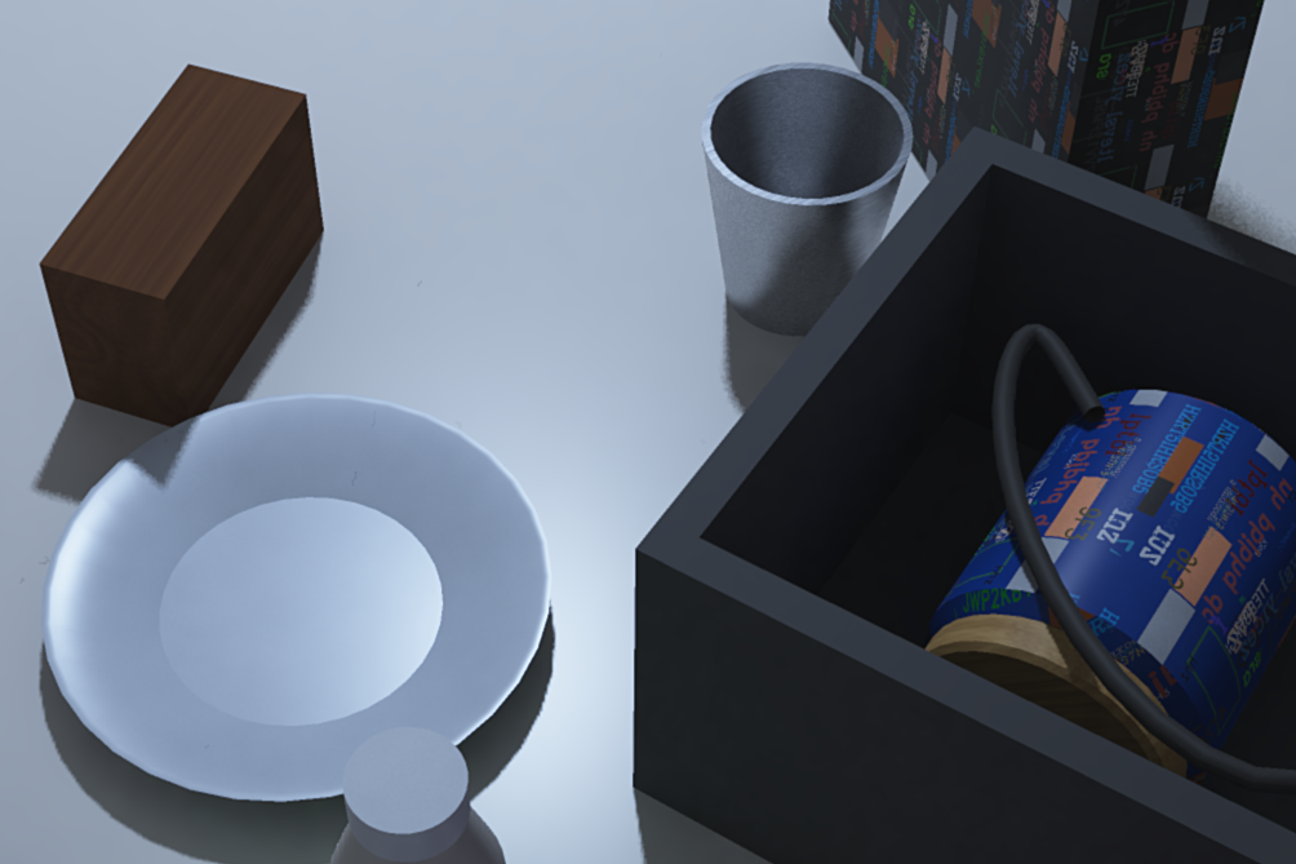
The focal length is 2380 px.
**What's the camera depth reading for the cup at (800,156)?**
33.8 inches

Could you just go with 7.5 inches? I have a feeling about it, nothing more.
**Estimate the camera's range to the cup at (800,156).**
33.8 inches

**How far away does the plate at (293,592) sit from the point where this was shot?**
30.8 inches

